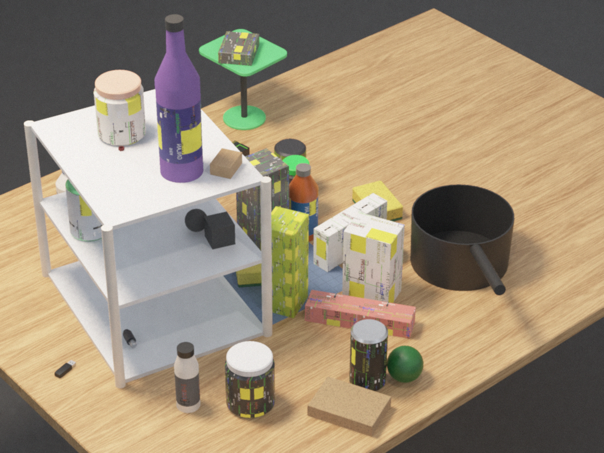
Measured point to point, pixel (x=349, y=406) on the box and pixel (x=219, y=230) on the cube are 39 cm apart.
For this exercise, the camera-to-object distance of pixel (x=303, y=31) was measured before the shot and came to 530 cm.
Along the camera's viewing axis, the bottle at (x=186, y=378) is 272 cm out.
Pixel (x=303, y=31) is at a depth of 530 cm.
